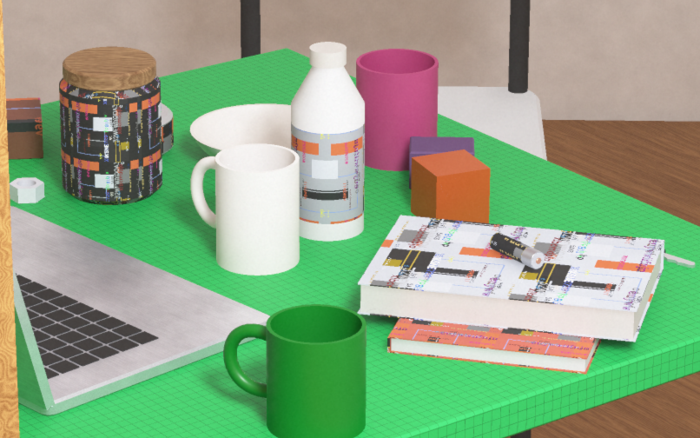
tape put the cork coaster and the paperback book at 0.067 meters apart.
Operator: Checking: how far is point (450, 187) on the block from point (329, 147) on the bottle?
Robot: 0.11 meters
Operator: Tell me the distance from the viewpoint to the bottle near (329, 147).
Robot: 2.42 meters
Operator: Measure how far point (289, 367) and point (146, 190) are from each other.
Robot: 0.48 meters
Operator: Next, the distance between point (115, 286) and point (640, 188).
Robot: 2.91 meters
